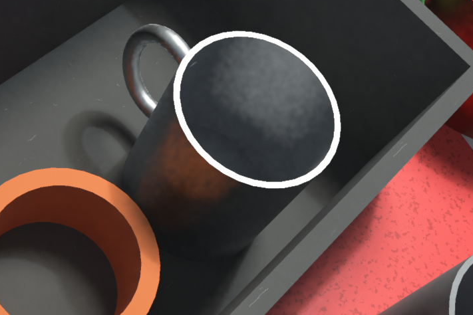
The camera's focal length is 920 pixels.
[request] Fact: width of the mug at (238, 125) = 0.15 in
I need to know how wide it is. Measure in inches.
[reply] That 0.15 in doesn't fit this picture. I'd estimate 4.4 in.
